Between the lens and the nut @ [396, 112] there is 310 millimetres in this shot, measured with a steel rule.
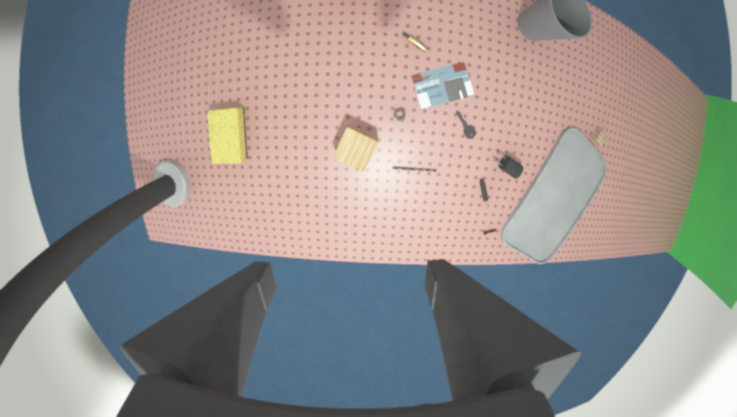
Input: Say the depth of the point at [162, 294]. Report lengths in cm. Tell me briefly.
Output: It's 148.6 centimetres away.
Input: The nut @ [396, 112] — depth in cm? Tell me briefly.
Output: The depth is 31 centimetres.
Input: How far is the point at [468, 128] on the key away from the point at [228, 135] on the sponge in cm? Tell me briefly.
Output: 31.2 centimetres
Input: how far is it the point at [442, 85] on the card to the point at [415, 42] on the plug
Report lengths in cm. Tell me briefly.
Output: It comes to 6.4 centimetres.
